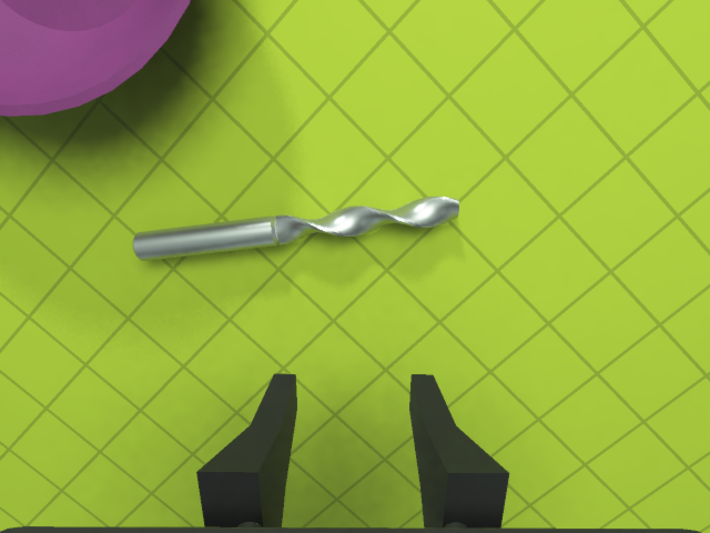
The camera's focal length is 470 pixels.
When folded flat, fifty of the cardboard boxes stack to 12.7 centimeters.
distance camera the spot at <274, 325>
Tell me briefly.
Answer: It's 18.4 centimeters away.
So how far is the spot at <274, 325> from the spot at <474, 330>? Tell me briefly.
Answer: Around 7.8 centimeters, point to point.
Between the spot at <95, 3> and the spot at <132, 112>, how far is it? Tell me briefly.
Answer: Just about 3.5 centimeters.
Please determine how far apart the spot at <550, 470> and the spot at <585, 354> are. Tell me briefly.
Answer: Roughly 5.3 centimeters in a straight line.
